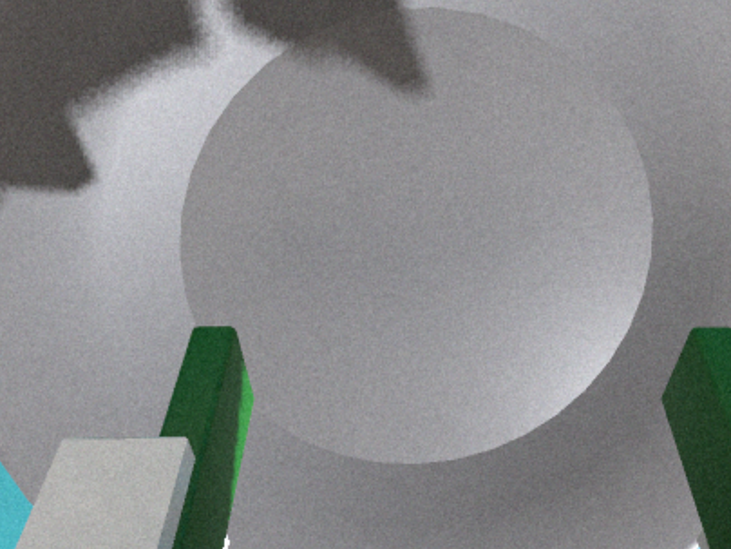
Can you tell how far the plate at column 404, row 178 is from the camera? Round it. Maybe 17cm.
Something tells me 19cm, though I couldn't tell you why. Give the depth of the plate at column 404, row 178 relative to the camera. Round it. 17cm, roughly.
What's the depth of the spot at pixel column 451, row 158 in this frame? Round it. It's roughly 17cm from the lens.
